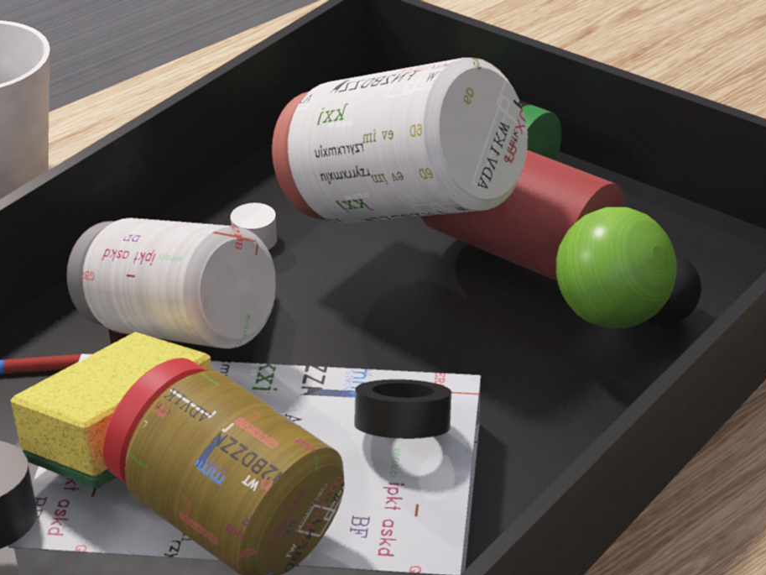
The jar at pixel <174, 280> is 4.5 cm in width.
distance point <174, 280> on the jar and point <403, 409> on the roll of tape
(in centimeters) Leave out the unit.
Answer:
10
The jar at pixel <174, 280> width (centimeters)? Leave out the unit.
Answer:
4.5
